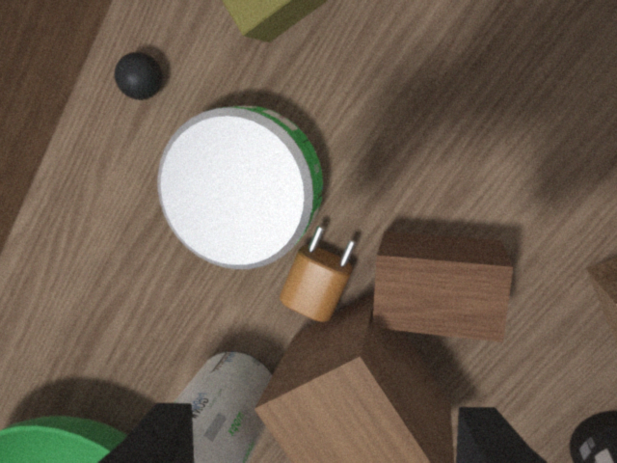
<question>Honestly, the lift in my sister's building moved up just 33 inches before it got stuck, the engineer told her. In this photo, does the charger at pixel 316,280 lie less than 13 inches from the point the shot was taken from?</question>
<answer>yes</answer>
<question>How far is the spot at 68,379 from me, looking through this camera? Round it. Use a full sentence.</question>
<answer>Along the camera's viewing axis, the spot at 68,379 is 15 inches out.</answer>
